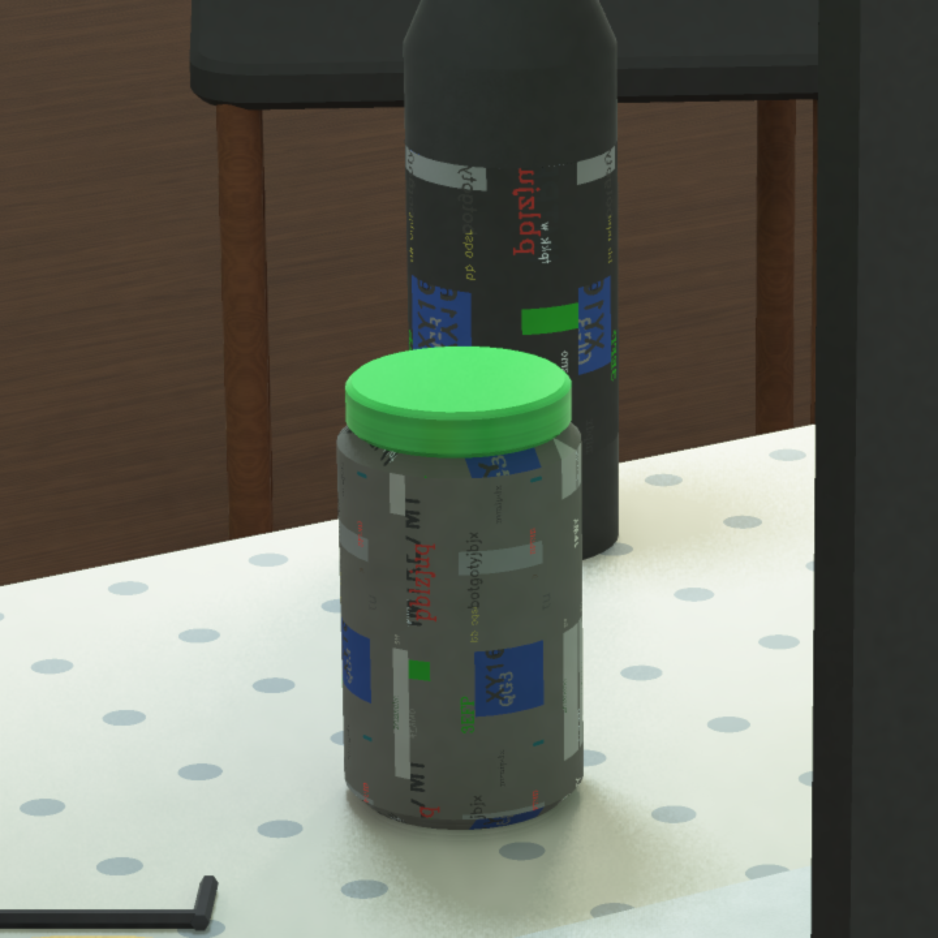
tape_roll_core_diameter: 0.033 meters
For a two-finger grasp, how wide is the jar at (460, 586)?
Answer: Somewhere near 0.08 meters.
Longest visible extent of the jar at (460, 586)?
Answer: around 0.15 meters
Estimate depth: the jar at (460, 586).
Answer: Depth: 1.6 meters.
